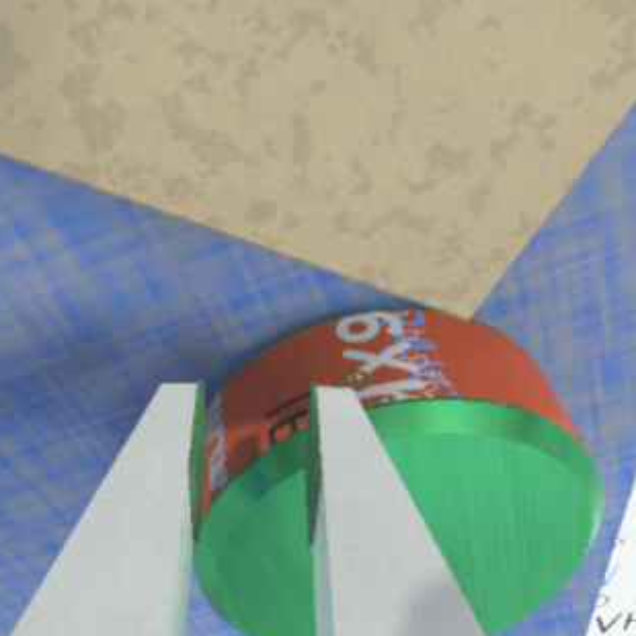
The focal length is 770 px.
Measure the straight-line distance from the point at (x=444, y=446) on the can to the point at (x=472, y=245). 6 cm
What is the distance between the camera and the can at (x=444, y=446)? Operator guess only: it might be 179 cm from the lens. 14 cm
